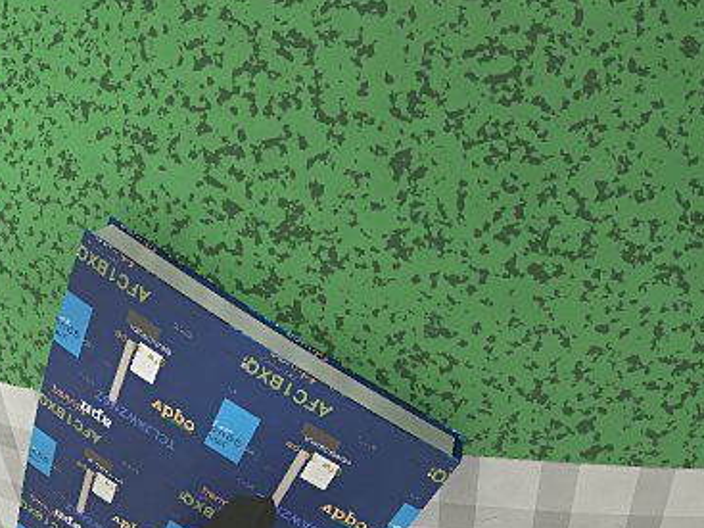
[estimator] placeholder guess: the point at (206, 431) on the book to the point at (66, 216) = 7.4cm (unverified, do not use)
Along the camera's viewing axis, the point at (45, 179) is 20.8cm out.
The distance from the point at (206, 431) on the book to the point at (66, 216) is 8.7cm.
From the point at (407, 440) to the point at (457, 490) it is 3.6cm.
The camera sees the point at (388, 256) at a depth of 18.6cm.
